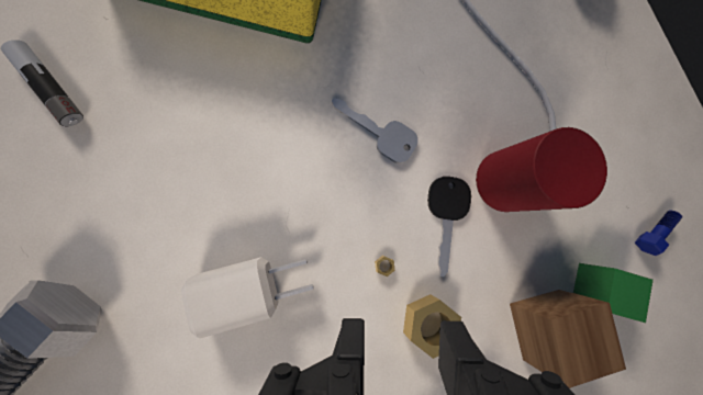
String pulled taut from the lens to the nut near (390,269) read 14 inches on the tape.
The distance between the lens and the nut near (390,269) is 14 inches.
